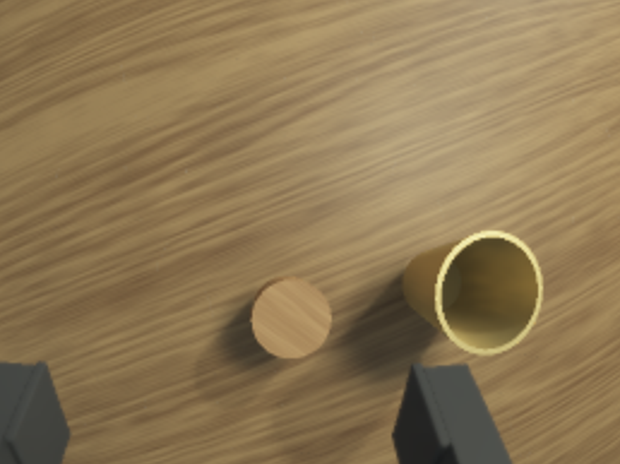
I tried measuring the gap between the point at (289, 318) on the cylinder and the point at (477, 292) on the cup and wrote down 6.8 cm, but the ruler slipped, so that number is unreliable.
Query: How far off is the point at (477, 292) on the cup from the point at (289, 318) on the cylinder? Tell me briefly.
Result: Around 12.8 cm.
